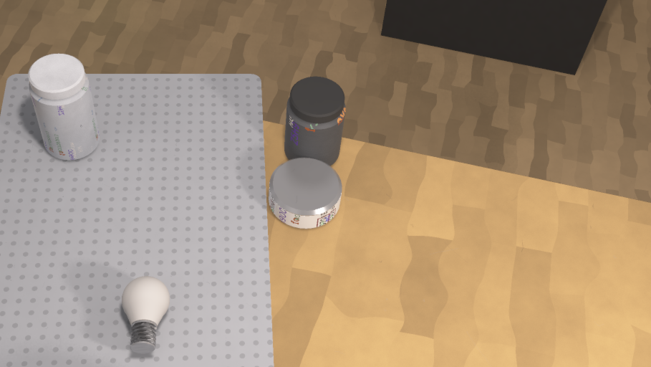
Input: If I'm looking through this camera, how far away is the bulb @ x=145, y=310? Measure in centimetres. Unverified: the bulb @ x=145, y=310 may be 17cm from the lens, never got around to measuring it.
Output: 90.3 cm
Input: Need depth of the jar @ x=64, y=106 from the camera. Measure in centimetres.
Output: 98.3 cm
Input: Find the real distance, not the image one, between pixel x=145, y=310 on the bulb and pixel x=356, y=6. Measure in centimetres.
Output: 146.5 cm
